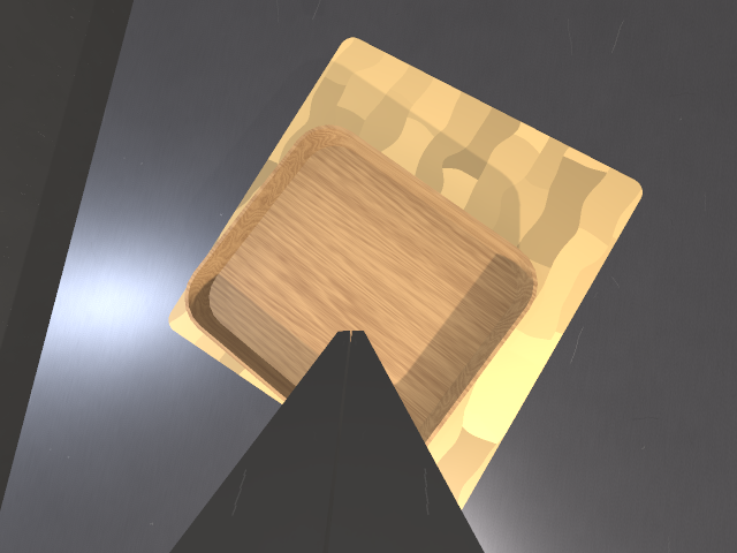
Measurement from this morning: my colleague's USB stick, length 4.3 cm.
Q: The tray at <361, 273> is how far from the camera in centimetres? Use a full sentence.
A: The distance between the lens and the tray at <361, 273> is 22.4 cm.
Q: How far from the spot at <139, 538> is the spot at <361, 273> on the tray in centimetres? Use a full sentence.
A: Going straight from the spot at <361, 273> on the tray to the spot at <139, 538> covers 27.6 cm.
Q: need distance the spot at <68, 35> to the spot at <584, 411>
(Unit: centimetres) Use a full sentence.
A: The vector from the spot at <68, 35> to the spot at <584, 411> has a length of 79.1 cm.
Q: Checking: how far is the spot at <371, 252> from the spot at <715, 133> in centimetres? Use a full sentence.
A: As the crow flies, the spot at <371, 252> to the spot at <715, 133> is 28.7 cm.
